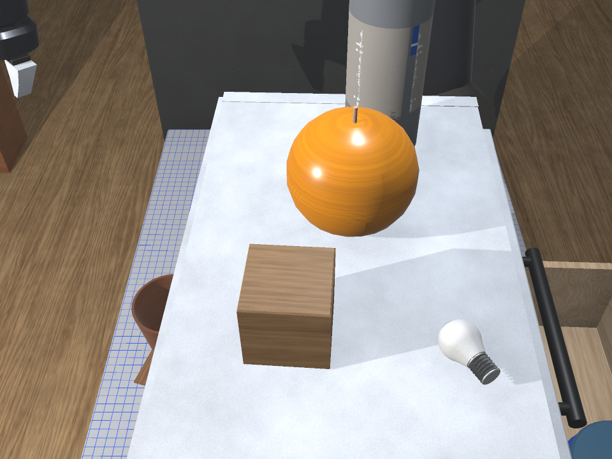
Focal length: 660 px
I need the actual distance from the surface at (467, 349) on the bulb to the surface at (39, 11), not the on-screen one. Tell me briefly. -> Estimated: 301.2 cm.
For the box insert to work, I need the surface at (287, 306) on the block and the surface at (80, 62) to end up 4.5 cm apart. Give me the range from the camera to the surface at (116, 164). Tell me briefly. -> It's about 213.2 cm away.
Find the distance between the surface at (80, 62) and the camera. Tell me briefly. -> I'd estimate 257.8 cm.
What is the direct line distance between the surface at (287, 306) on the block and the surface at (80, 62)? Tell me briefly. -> 251.1 cm or so.
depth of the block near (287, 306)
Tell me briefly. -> Somewhere near 32.4 cm.
